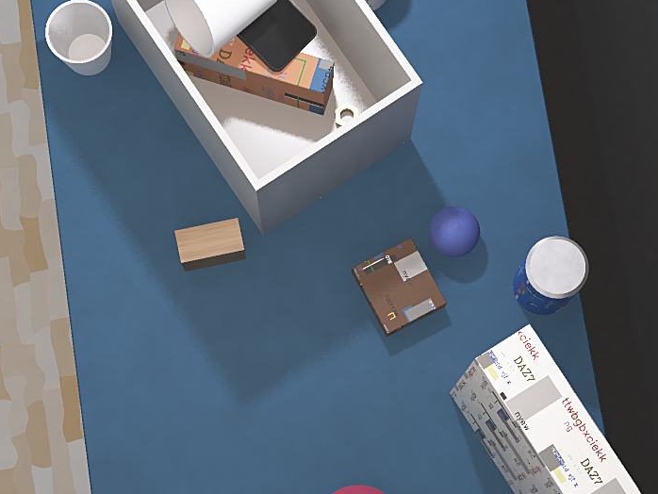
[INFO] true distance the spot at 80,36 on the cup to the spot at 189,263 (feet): 1
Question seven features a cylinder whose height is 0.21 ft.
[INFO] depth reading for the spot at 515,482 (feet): 6
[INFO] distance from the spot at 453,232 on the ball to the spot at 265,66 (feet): 1
